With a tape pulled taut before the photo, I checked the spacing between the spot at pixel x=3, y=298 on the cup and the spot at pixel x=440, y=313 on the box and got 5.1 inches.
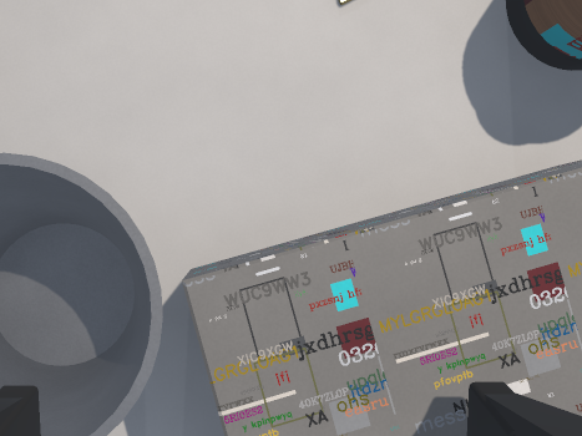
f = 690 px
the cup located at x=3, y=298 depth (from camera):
7.9 inches.
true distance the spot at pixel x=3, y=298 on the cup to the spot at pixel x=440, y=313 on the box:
5.1 inches.
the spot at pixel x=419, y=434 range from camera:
5.4 inches.
